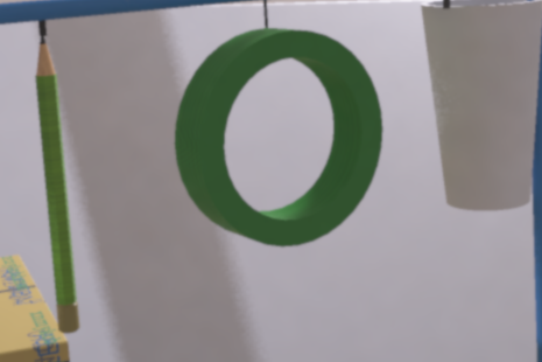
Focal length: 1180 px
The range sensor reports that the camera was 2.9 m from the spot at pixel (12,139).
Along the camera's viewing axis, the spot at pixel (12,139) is 2.9 m out.
